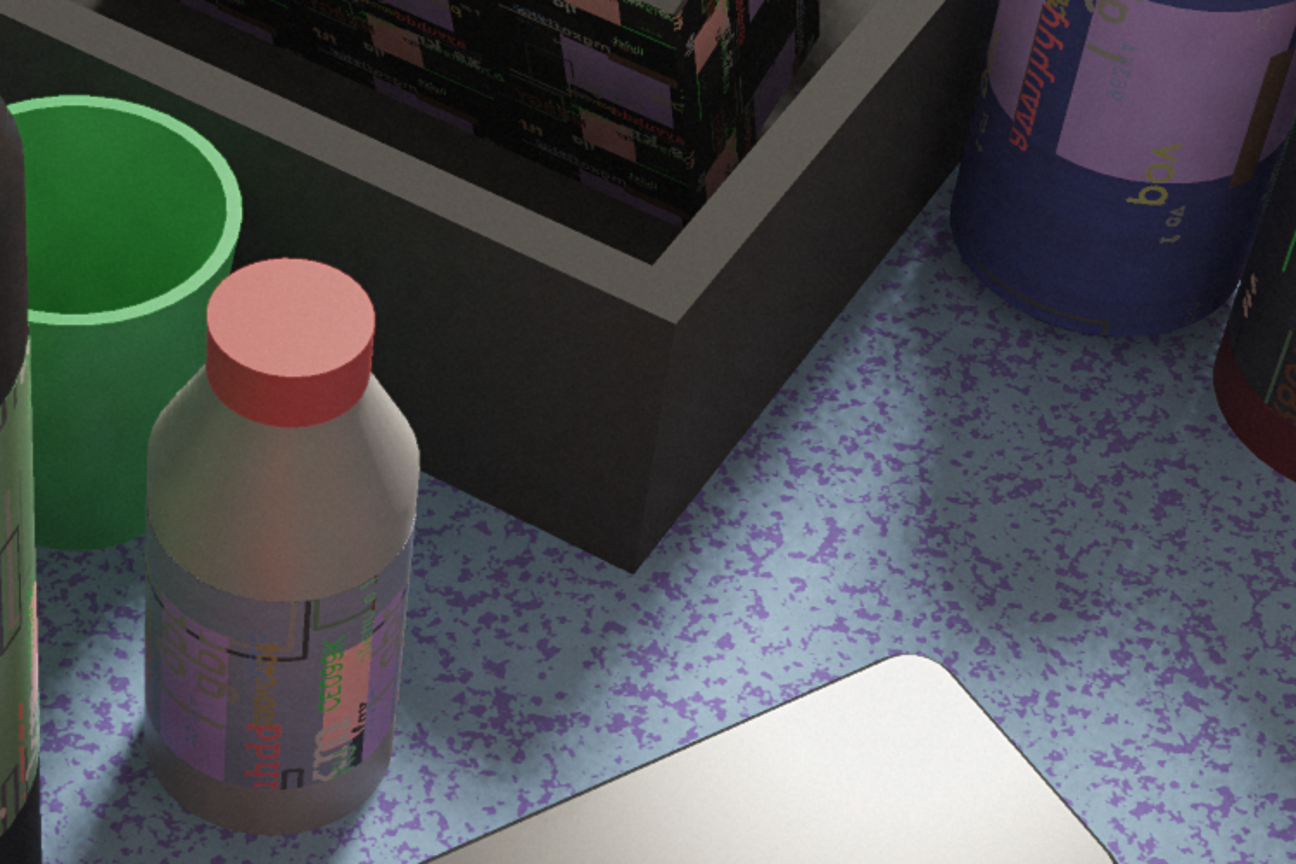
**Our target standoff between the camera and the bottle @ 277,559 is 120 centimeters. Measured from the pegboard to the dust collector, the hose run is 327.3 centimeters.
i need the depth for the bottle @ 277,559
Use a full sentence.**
The bottle @ 277,559 sits 64.8 centimeters from the camera.

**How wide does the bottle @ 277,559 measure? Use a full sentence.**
For the bottle @ 277,559, the width is 5 centimeters.

